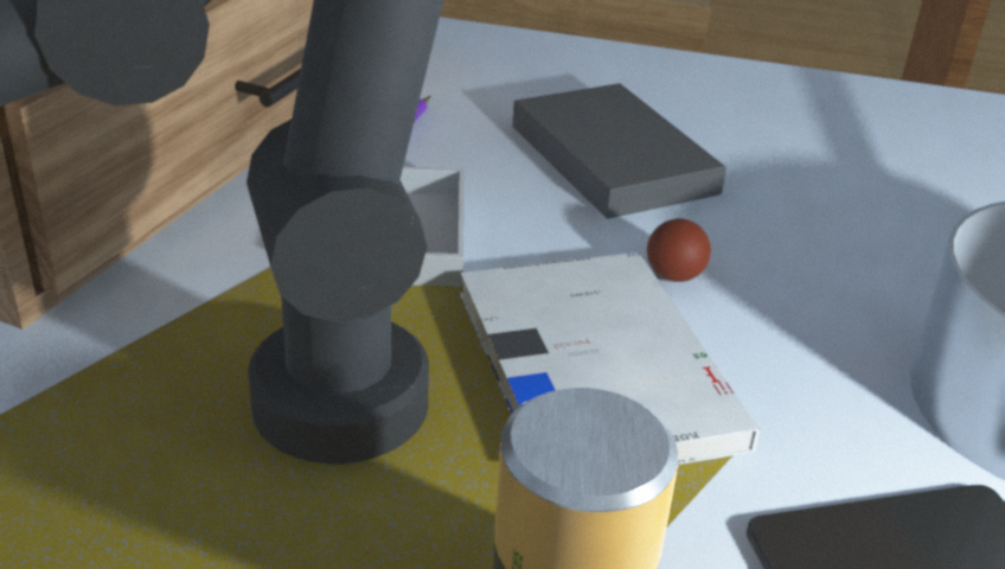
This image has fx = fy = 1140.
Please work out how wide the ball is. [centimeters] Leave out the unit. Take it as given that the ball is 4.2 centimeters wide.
4.2

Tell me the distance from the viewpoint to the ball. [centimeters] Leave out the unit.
74.9

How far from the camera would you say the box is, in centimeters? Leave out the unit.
87.9

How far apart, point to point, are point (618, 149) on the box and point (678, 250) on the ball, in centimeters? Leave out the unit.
15.5

